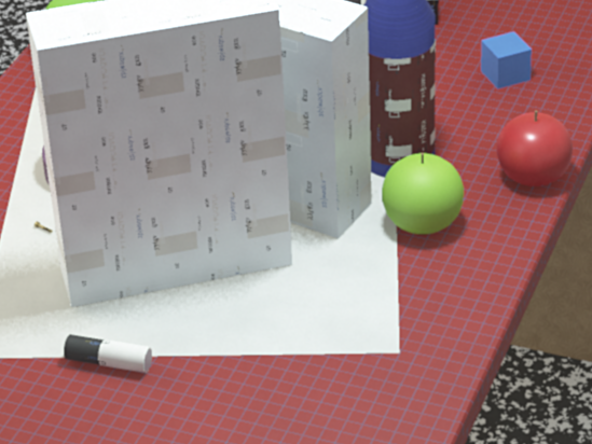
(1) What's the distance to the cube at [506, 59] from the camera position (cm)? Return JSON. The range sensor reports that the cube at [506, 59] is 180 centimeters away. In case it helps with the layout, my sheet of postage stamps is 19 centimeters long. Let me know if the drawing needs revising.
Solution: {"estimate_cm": 180}
